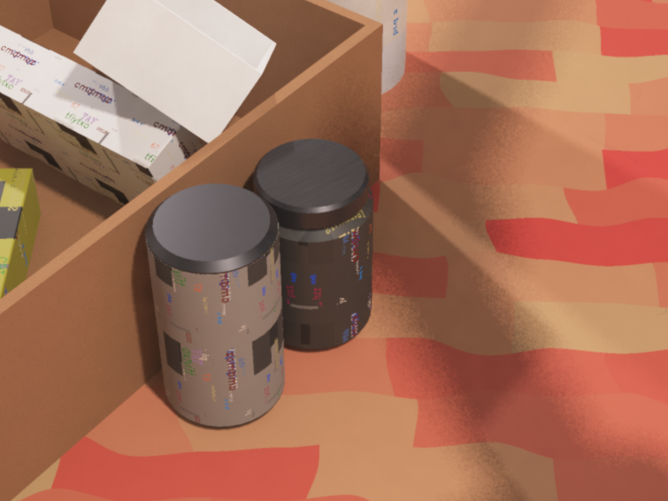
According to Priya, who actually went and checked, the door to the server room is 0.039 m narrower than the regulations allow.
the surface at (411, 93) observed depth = 0.97 m
